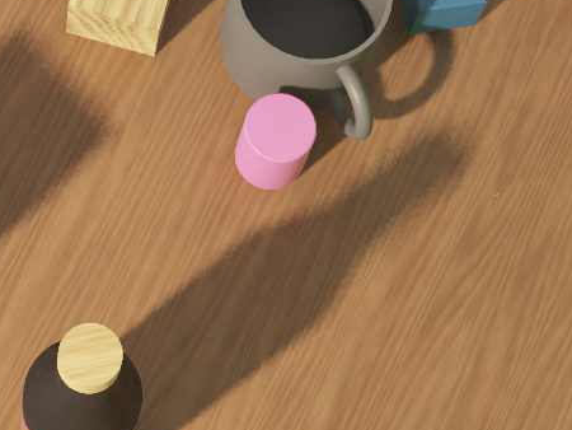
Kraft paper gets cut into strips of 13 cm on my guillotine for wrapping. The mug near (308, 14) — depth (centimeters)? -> 137.5
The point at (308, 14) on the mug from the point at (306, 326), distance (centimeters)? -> 19
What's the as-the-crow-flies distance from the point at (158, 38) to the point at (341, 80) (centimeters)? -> 11.2
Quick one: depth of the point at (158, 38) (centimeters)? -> 134.5
